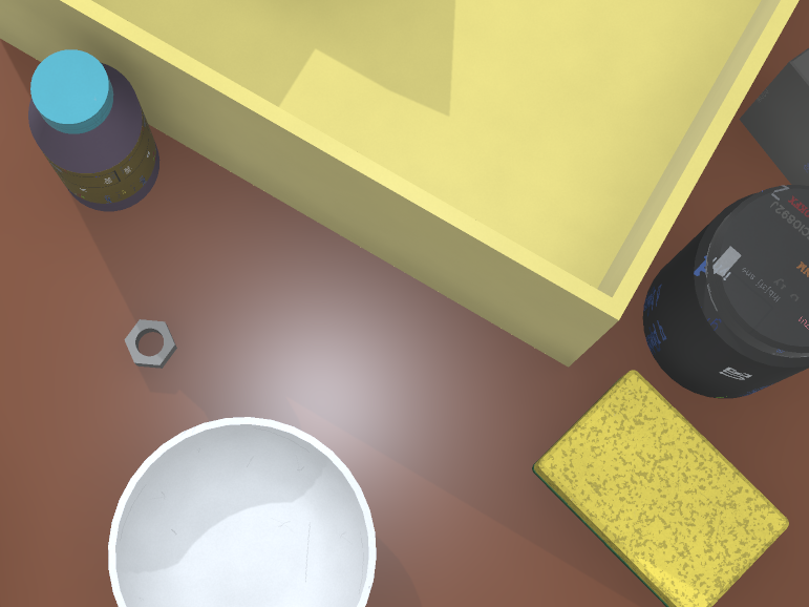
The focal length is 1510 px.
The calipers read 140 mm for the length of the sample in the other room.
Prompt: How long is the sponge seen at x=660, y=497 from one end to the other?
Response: Roughly 92 mm.

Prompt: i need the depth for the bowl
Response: 644 mm or so.

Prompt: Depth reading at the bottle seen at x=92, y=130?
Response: 590 mm, roughly.

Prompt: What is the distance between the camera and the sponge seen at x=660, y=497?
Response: The depth is 628 mm.

